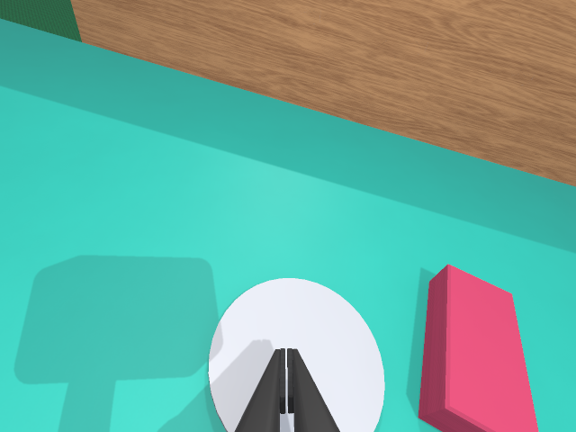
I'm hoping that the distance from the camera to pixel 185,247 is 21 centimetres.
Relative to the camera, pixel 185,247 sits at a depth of 18.1 centimetres.
